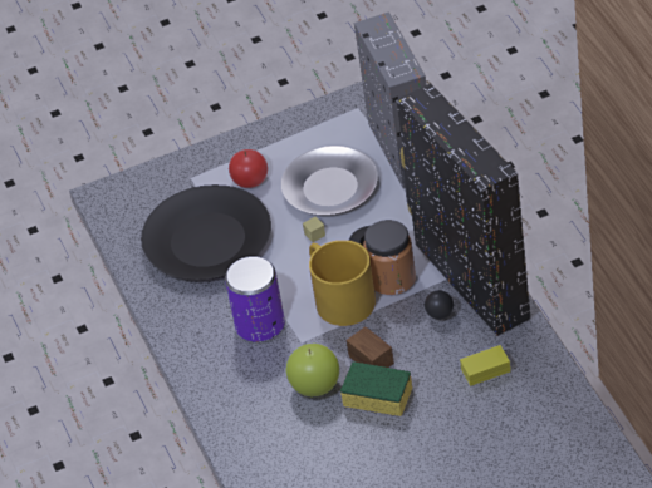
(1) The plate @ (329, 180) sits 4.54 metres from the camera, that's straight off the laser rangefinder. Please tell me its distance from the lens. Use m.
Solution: 4.54 metres.
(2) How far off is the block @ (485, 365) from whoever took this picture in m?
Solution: Around 4.19 metres.
